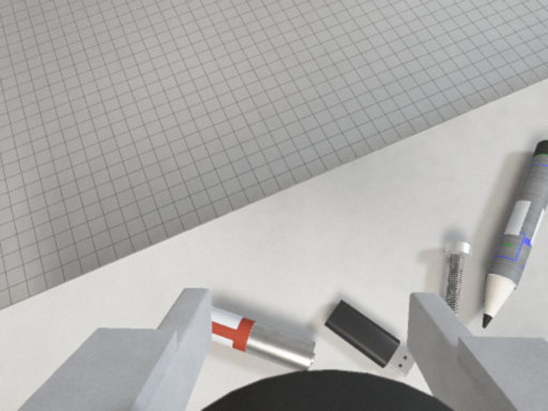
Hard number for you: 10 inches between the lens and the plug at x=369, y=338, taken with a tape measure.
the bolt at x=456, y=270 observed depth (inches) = 10.4
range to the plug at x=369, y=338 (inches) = 10
